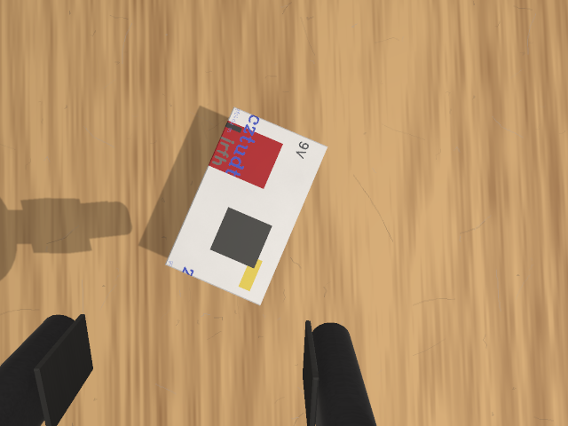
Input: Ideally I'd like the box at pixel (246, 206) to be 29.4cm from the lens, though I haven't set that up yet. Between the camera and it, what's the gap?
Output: 25.9cm
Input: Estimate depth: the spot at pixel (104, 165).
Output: 29.4cm
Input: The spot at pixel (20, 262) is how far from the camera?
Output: 28.8cm
